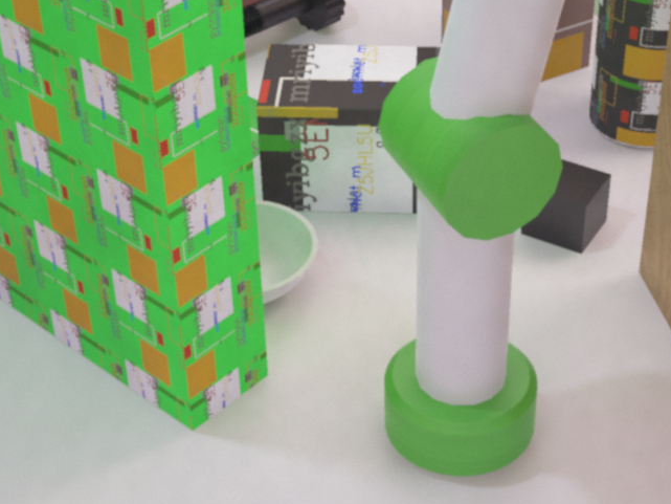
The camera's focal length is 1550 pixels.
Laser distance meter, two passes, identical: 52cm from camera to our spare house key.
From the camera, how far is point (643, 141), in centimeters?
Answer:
92.1
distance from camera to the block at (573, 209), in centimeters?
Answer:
83.8
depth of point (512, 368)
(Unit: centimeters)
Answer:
73.3
